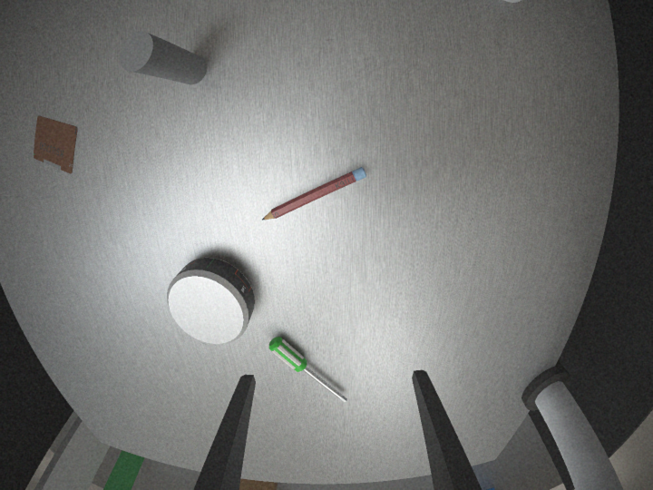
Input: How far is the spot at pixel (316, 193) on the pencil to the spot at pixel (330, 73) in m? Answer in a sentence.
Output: The distance is about 0.101 m.
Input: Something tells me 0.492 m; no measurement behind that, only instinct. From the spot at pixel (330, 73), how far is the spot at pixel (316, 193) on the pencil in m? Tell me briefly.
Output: approx 0.101 m
